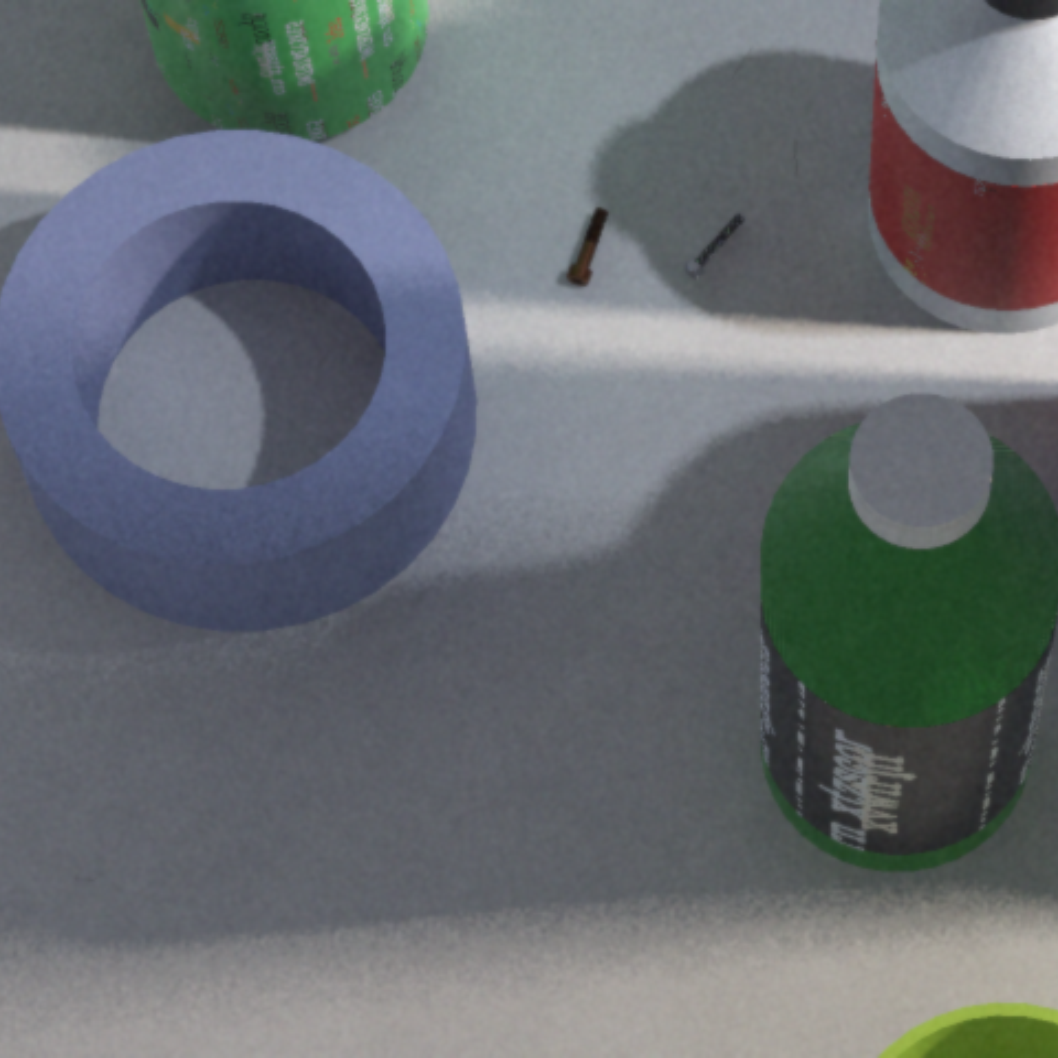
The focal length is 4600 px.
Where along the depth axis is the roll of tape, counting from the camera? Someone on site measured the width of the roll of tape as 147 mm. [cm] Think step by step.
Physical span = 14.7 cm, as given
Opposite edges: (16, 454), (461, 306)
Span in pixels = √((461 − 16)² + (454 − 306)²) = 469 px
Distance from the camera = focal length × physical span ÷ span in pixels = 4600 × 14.7 ÷ 469 = 144.2 cm
